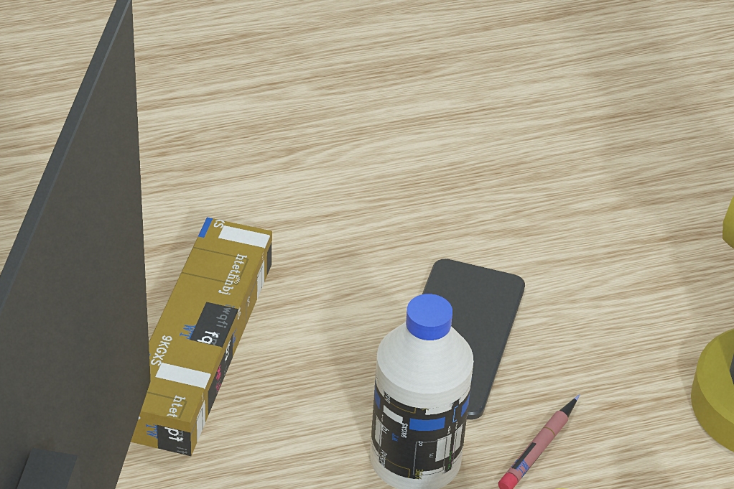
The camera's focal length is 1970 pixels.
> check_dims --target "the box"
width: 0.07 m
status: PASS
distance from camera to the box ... 1.66 m
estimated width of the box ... 0.07 m
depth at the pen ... 1.62 m
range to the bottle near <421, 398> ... 1.52 m
